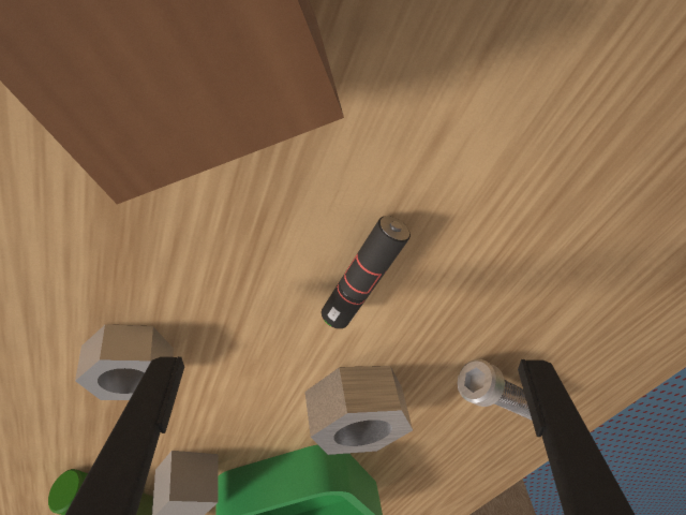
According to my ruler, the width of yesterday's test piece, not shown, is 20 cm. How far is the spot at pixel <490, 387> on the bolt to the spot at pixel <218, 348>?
11.1 cm
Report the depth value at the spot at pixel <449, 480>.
35 cm
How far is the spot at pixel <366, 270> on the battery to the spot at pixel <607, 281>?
10.3 cm
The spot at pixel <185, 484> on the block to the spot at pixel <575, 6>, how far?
23.8 cm
